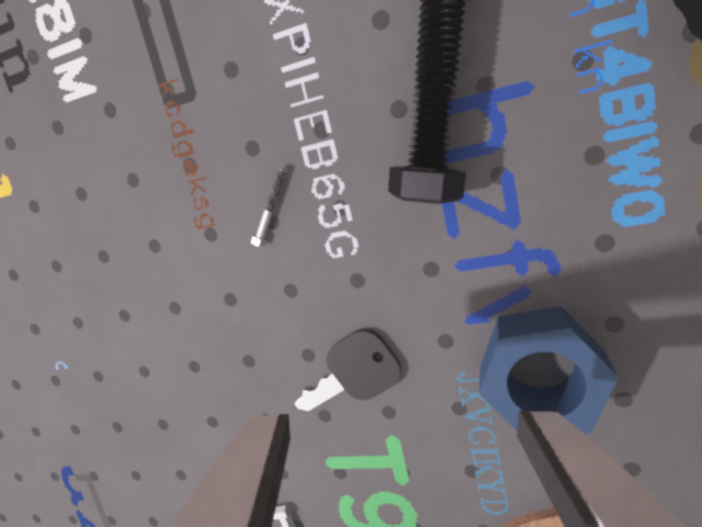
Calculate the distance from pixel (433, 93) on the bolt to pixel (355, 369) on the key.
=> Approx. 9.3 centimetres
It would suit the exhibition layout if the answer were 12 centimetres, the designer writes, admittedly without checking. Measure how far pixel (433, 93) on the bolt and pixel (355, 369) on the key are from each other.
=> Approx. 9.3 centimetres
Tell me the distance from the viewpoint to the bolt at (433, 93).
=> Approx. 12.3 centimetres
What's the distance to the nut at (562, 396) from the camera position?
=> Approx. 14.1 centimetres
